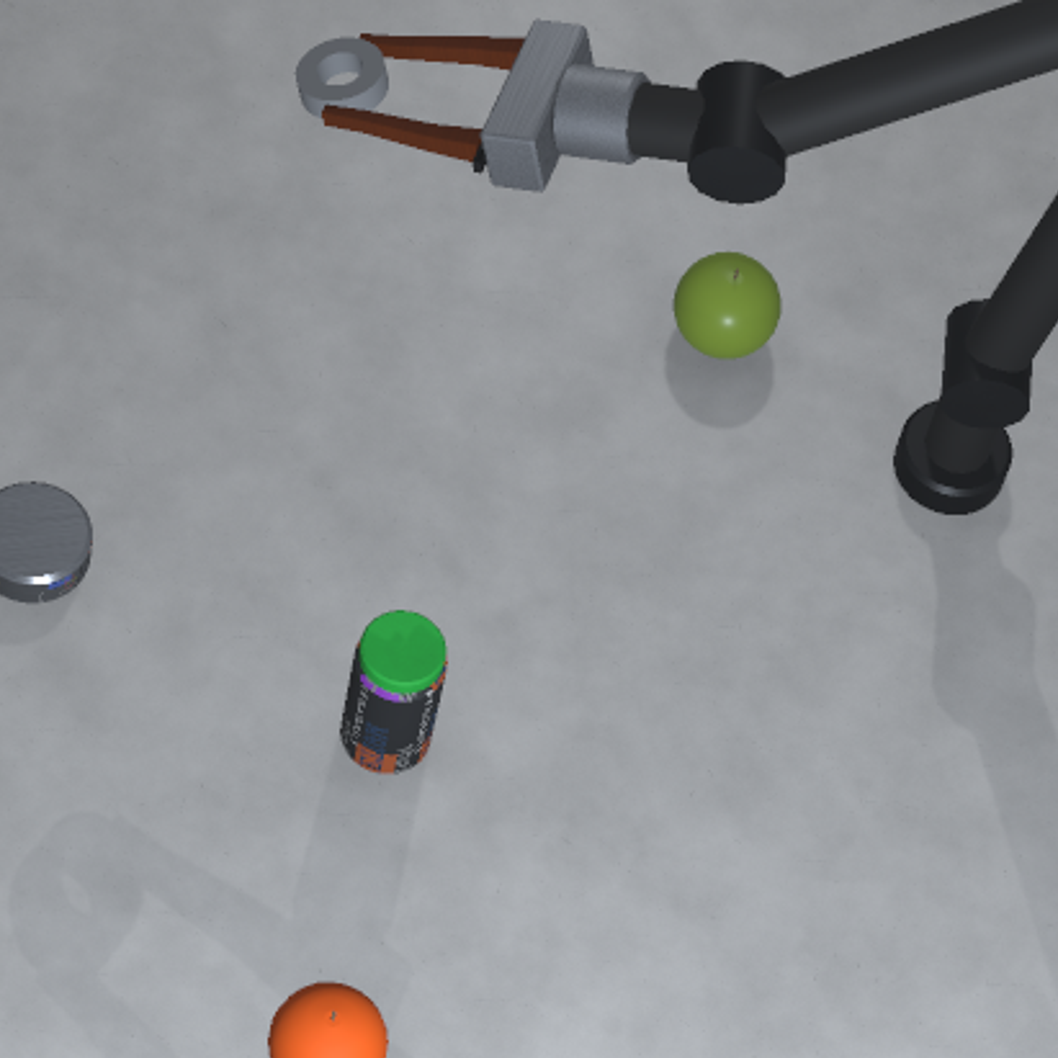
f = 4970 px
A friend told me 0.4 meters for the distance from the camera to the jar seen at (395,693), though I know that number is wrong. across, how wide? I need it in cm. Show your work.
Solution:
Depth ≈ 343.2 cm
Endpoints: (348, 682), (439, 701)
Span in pixels = √((439 - 348)² + (701 - 682)²) = 93 px
Real span = depth × span in pixels / focal length = 343.2 × 93 / 4970 = 6.4 cm
